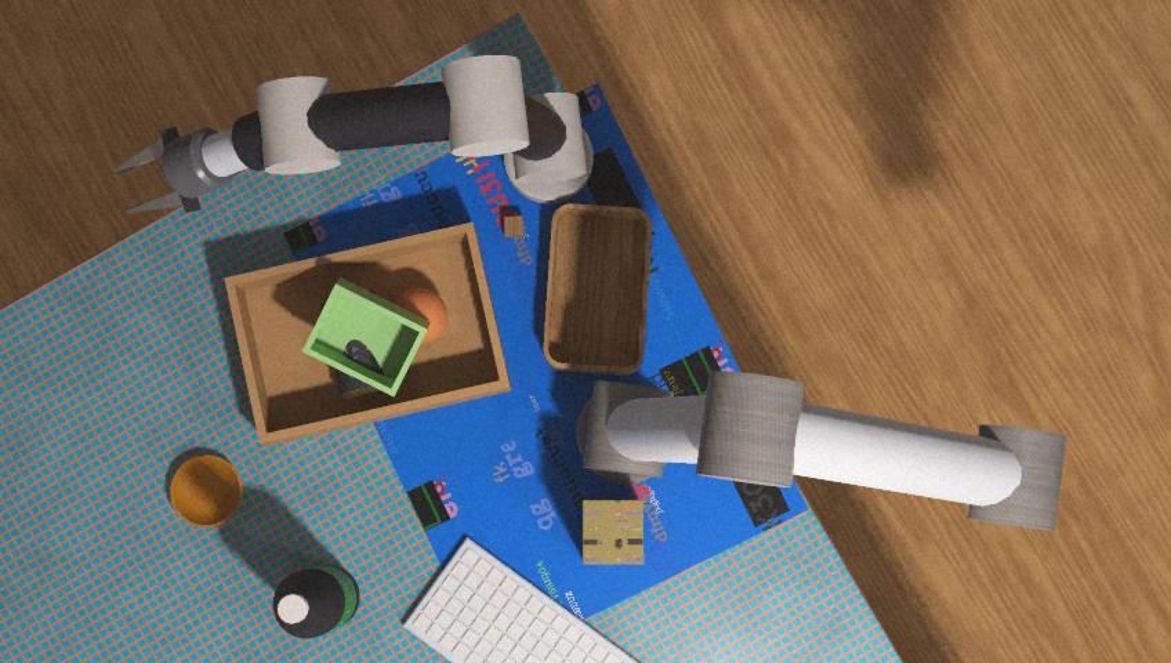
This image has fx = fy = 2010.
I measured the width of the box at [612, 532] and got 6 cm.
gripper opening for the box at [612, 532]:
6 cm.
